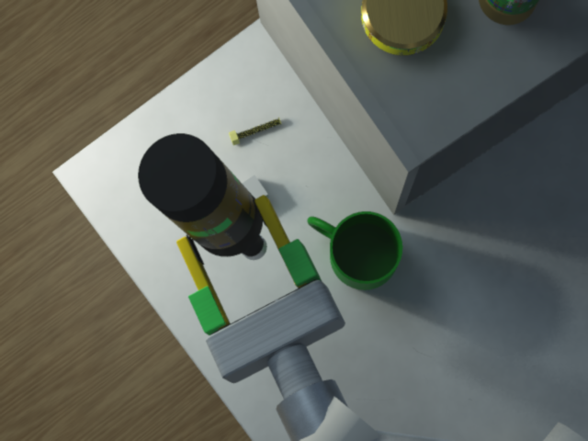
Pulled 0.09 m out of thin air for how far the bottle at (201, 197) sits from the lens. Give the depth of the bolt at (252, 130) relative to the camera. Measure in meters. approx. 1.75 m
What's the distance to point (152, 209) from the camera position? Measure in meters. approx. 1.75 m
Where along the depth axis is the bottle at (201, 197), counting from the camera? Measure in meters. approx. 1.31 m
